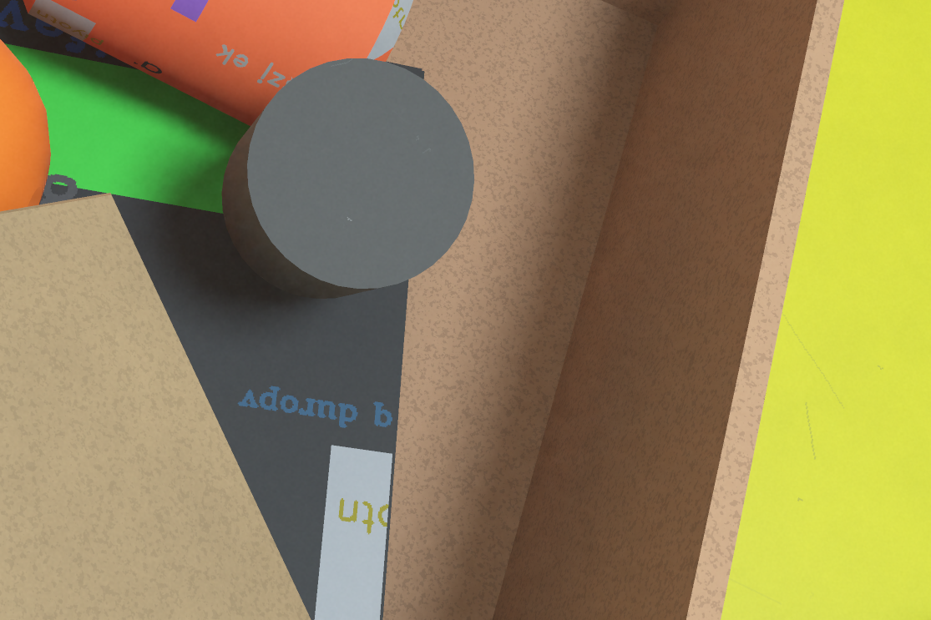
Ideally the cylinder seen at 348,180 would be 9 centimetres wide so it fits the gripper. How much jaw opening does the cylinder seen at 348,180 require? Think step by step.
Distance from the camera ≈ 26.6 cm
Edge pixels: (260, 114), (441, 256)
Size in pixels = √((441 - 260)² + (256 - 114)²) = 230 px
Focal length ≈ 1320 px
Actual size = distance from the camera · size in pixels / focal length = 26.6 · 230 / 1320 = 4.6 cm
